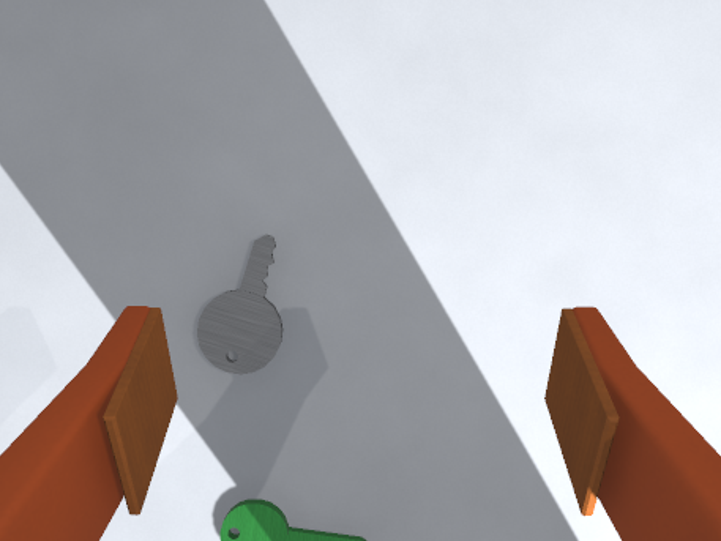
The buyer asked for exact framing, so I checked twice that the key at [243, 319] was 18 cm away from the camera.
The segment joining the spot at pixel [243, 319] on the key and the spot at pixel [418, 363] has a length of 4.8 cm.
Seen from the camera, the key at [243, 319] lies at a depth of 18 cm.
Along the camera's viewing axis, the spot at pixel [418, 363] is 18.4 cm out.
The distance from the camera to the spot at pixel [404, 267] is 18.1 cm.
